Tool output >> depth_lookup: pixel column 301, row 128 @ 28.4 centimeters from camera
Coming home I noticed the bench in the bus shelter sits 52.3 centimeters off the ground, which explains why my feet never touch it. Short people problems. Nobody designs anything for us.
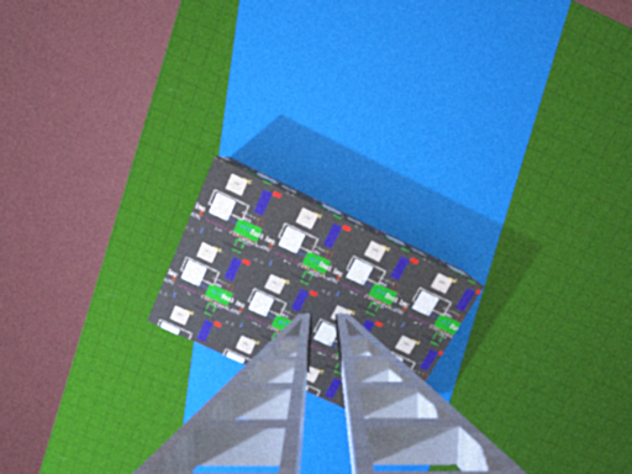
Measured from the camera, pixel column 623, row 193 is 28.8 centimeters away.
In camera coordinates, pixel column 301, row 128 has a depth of 28.4 centimeters.
